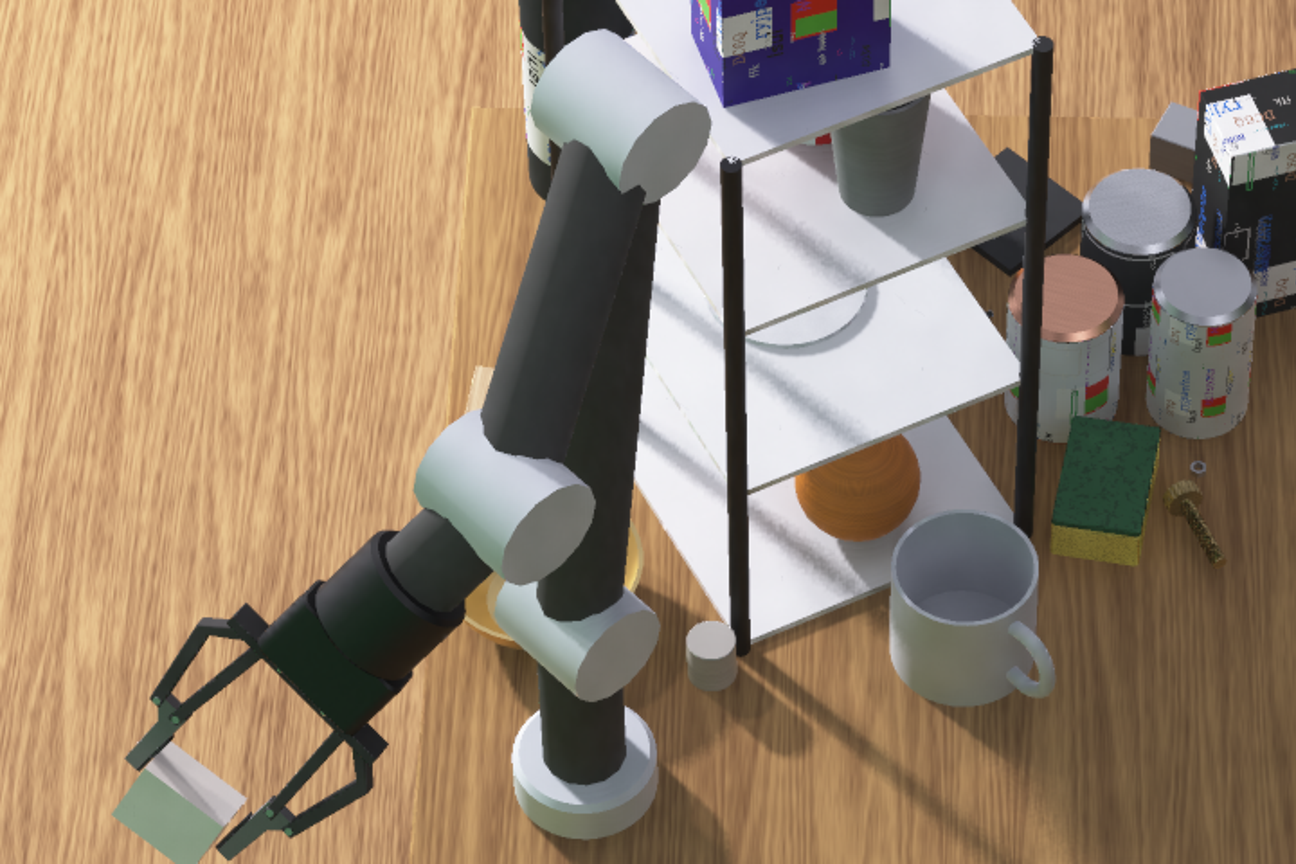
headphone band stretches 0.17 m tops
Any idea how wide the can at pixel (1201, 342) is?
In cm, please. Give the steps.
Depth: about 376.8 cm
Edges: (1150, 339), (1251, 347)
Span in the image = sqrt((1251 - 1150)^2 + (347 - 339)^2) = 101 px
Focal length: about 5920 px
Physical span = depth * span in the image / focal length = 376.8 * 101 / 5920 = 6.4 cm
